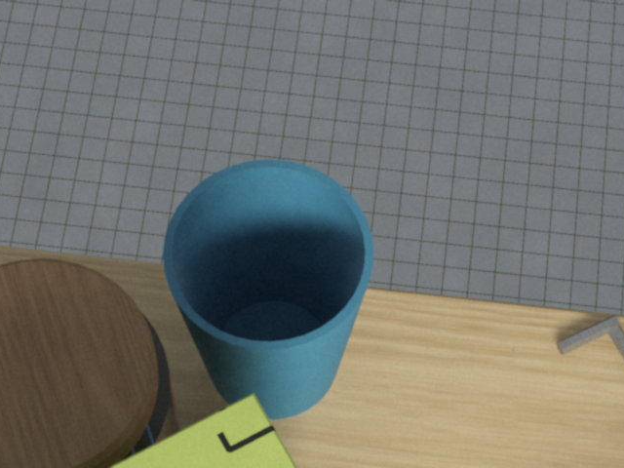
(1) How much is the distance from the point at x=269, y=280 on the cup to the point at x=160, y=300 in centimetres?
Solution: 4.8
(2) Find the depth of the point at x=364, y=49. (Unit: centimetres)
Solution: 178.5
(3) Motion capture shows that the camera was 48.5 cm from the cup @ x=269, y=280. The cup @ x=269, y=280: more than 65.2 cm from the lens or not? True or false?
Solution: false
